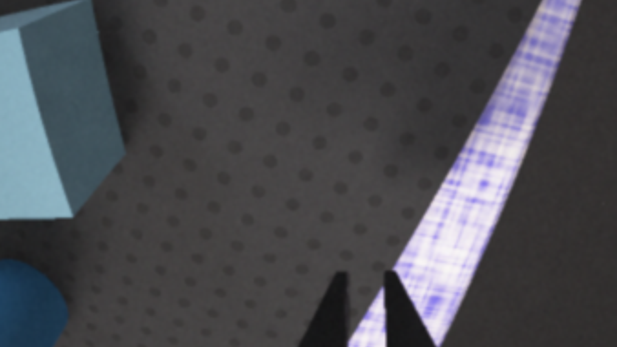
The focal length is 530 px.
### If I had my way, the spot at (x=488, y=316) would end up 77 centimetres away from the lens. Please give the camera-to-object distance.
94 centimetres.

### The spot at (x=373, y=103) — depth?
12.2 centimetres.

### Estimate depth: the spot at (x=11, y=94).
9.5 centimetres.

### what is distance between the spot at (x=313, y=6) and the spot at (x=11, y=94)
6.6 centimetres.

